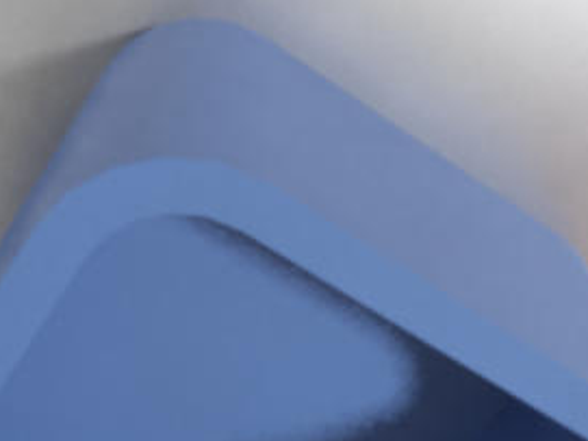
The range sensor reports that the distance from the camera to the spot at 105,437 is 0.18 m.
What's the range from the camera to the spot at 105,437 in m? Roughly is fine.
Depth: 0.18 m.

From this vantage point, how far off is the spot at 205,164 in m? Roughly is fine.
The camera is 0.1 m from the spot at 205,164.

